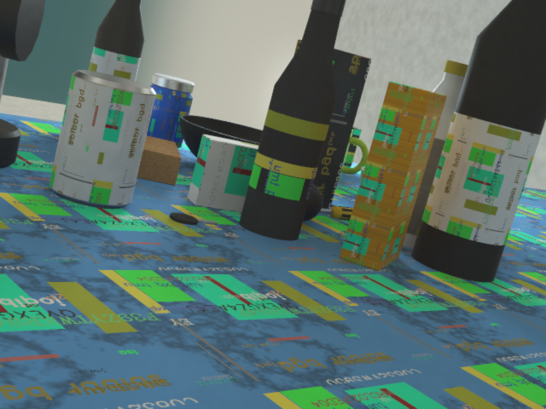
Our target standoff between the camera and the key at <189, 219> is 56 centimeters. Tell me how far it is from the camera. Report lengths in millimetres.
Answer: approx. 743mm
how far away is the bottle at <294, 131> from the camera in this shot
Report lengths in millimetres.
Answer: approx. 748mm
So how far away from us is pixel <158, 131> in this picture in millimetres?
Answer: approx. 1103mm
